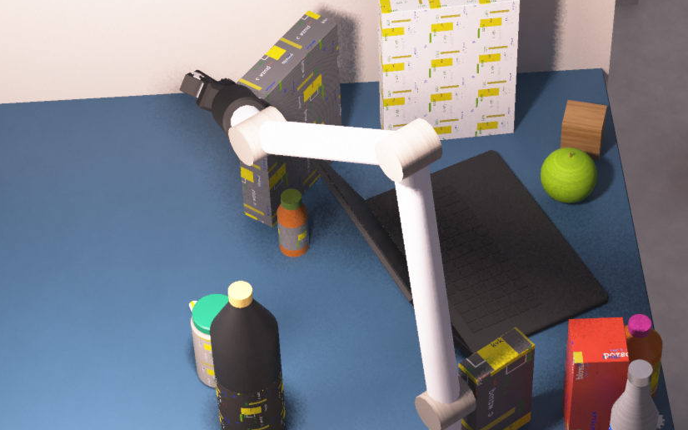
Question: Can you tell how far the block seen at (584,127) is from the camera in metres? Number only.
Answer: 3.14

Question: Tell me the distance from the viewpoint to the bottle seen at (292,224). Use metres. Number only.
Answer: 3.02

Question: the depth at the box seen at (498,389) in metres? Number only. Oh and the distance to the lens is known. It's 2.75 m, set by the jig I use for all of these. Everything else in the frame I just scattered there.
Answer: 2.75

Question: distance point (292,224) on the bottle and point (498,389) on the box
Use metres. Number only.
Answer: 0.44

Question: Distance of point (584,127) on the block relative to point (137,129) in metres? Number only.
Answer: 0.69

